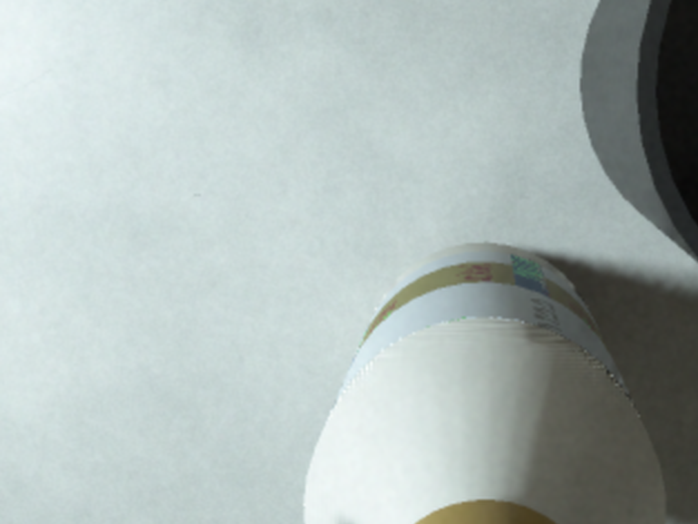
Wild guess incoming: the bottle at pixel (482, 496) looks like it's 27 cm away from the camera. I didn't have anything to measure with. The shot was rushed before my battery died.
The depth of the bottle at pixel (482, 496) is 15.4 cm.
